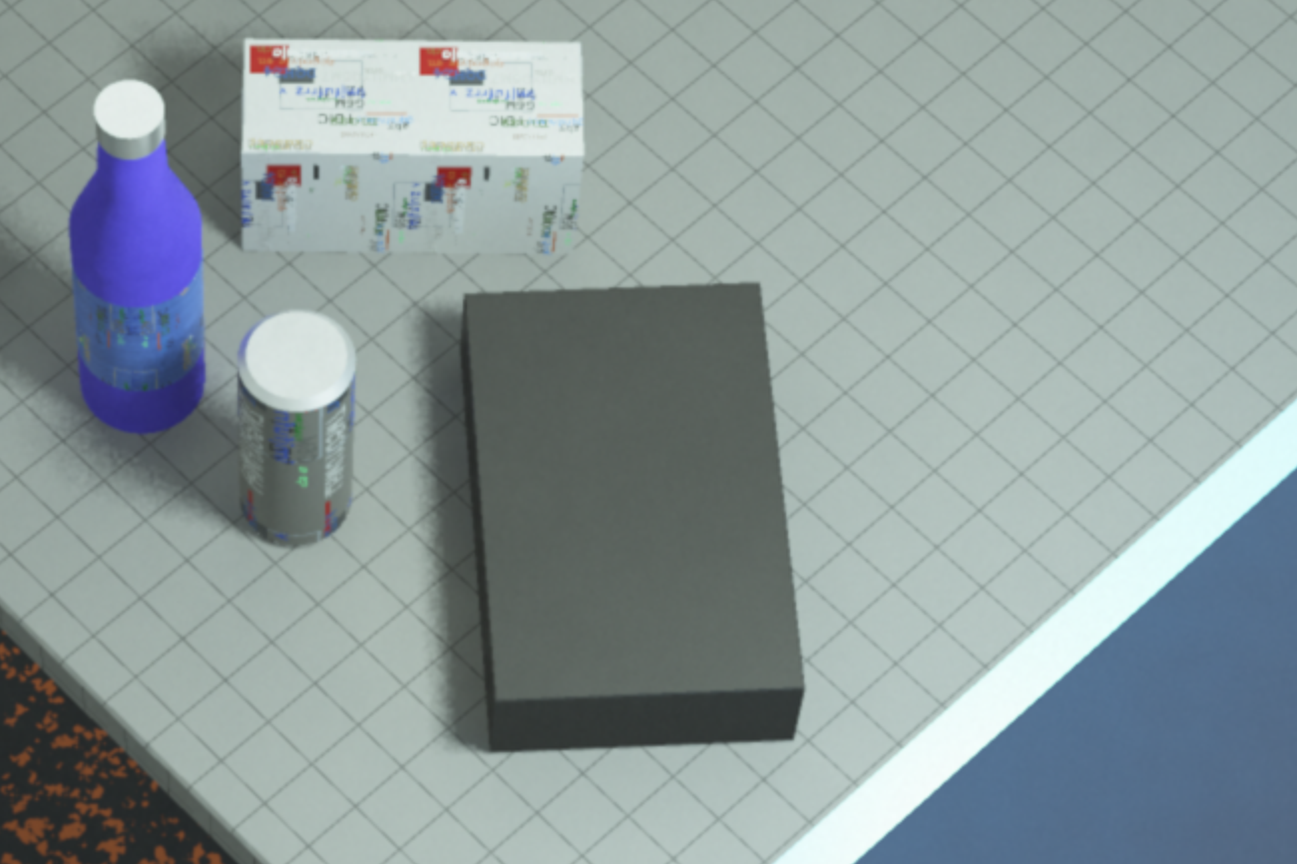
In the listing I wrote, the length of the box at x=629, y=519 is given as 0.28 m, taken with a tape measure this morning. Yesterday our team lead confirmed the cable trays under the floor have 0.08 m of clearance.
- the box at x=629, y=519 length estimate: 0.28 m
